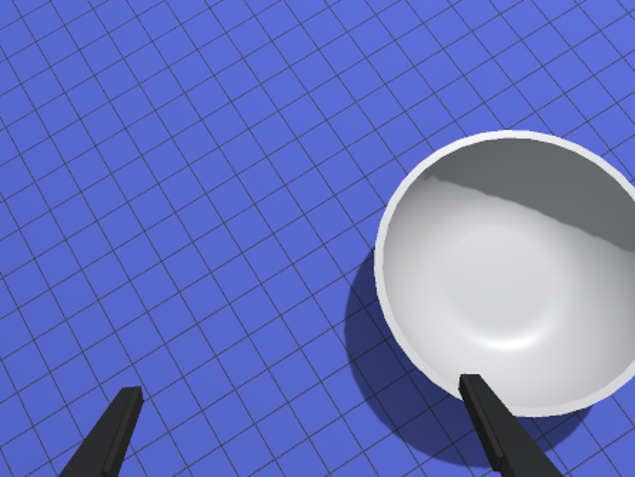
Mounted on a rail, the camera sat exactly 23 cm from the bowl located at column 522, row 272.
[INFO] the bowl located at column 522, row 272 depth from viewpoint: 23 cm
